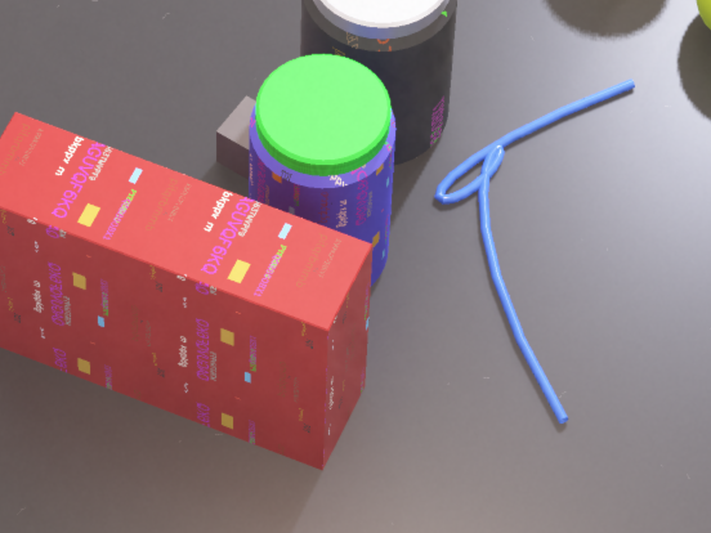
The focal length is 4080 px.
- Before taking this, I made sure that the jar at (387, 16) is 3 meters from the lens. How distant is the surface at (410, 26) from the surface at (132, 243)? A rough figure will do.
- Roughly 0.3 meters
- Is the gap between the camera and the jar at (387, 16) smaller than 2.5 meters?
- Nope
